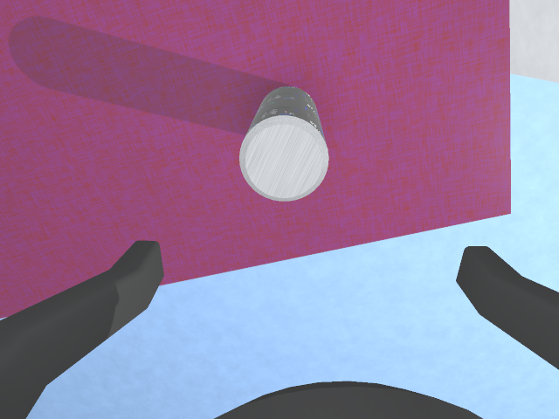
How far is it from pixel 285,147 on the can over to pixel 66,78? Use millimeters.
Roughly 240 millimeters in a straight line.
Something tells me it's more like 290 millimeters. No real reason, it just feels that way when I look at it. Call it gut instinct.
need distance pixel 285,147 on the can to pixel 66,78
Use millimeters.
Roughly 240 millimeters in a straight line.
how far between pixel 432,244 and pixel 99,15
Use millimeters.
They're about 1207 millimeters apart.
